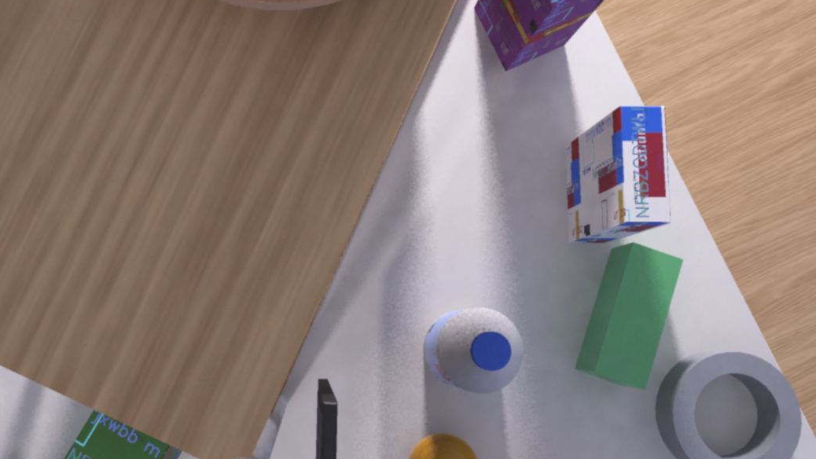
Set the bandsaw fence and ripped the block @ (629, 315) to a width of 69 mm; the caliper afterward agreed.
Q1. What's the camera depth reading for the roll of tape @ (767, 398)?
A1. 946 mm

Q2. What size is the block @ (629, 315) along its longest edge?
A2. 123 mm

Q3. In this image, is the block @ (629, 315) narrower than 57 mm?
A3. no

